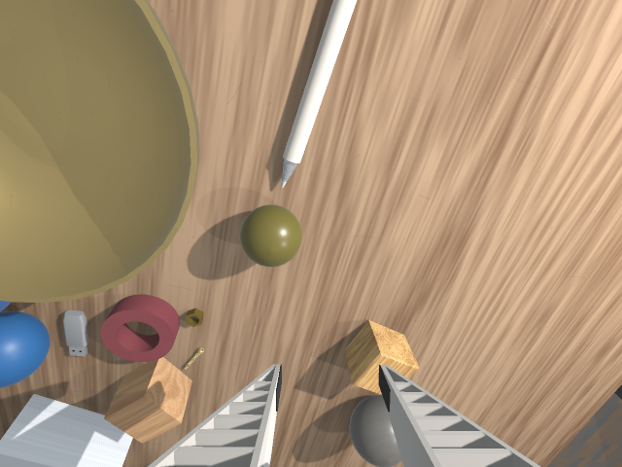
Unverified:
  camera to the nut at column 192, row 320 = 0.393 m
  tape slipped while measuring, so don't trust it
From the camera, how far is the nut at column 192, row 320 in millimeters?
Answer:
It's 284 millimeters away.
